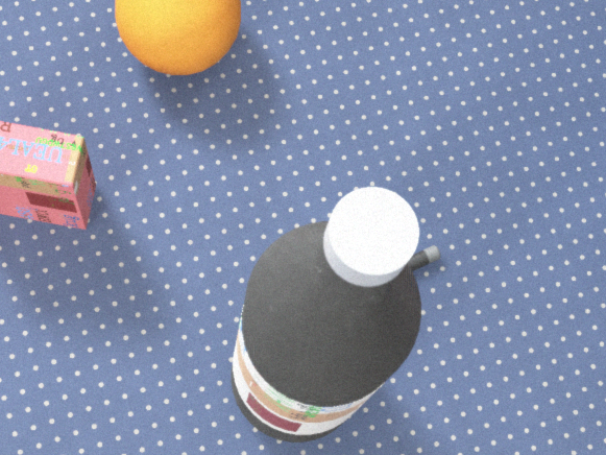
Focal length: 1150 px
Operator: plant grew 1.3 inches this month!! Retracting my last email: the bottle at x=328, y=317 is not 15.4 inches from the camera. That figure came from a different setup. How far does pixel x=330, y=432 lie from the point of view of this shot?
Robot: 25.7 inches
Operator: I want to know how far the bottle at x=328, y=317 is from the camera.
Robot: 17.3 inches
